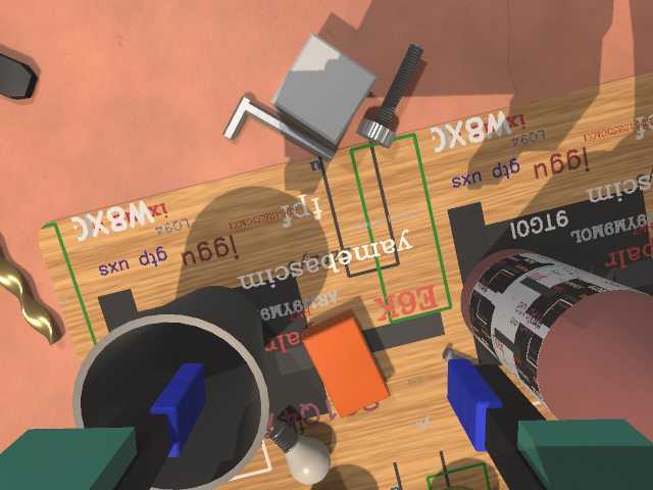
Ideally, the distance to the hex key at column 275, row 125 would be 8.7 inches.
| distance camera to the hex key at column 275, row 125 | 9.9 inches |
